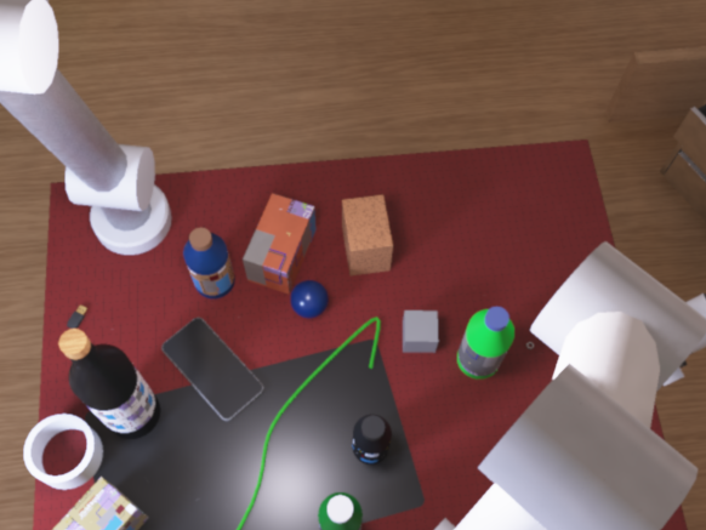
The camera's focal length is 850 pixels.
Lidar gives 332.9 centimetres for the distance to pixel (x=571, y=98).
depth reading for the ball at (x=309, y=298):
171.5 centimetres
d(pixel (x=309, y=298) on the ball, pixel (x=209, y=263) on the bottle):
21.4 centimetres
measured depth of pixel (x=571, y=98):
332.9 centimetres
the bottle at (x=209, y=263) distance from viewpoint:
165.8 centimetres
